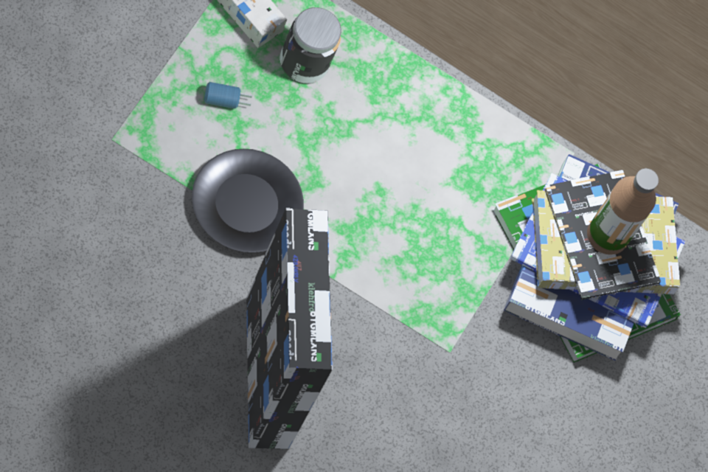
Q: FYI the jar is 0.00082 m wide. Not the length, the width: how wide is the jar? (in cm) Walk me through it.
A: 0.00082 m can't be right, so I'll go by the picture.
Depth: about 395.8 cm
Edges: (287, 35), (334, 54)
Size in pixels = sqrt((334 - 287)^2 + (54 - 35)^2) = 51 px
Focal length: about 2850 px
True size = depth * size in pixels / focal length = 395.8 * 51 / 2850 = 7.1 cm
